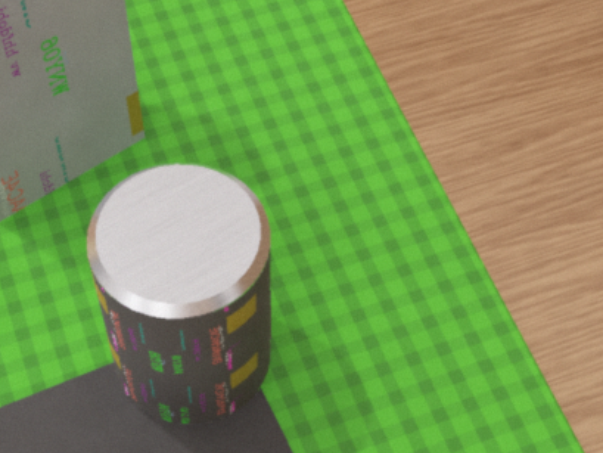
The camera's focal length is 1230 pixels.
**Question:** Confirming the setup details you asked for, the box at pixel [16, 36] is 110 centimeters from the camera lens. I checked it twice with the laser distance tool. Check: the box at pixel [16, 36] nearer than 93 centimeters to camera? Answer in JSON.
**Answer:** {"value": false}

